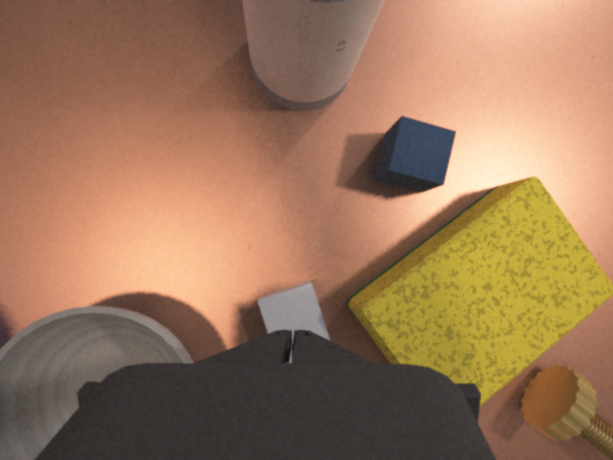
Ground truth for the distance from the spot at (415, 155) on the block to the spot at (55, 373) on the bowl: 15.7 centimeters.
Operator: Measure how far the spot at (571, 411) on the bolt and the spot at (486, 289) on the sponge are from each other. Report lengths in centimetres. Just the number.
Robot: 5.7
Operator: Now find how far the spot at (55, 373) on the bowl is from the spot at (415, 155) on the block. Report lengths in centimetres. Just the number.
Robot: 15.7
